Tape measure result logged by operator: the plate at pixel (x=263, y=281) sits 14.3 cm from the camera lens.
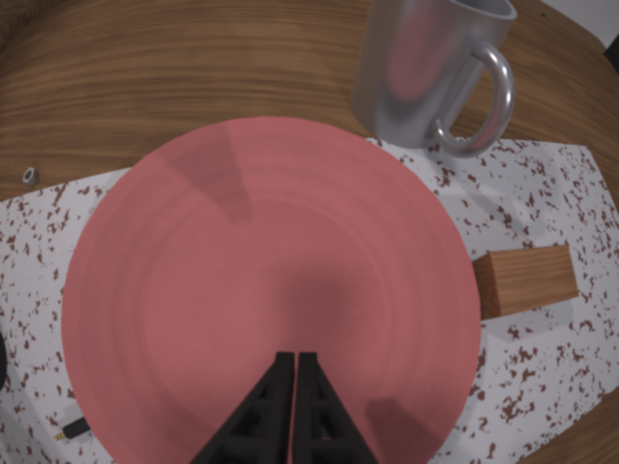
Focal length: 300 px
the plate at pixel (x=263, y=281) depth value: 14.3 cm.
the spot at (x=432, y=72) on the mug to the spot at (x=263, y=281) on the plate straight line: 13.4 cm.
